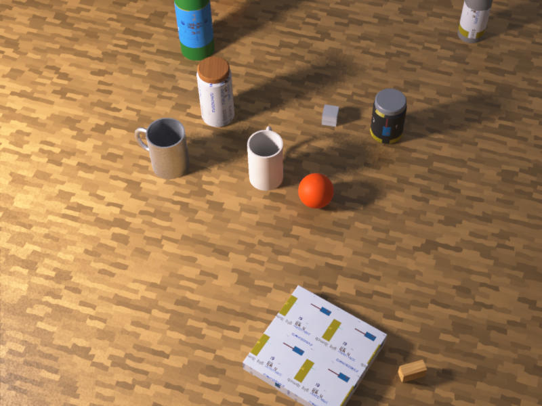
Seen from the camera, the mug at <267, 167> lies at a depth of 1.72 meters.
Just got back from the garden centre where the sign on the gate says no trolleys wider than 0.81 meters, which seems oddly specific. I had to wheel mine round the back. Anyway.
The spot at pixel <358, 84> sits 1.94 meters from the camera.
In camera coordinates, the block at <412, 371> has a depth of 1.53 meters.
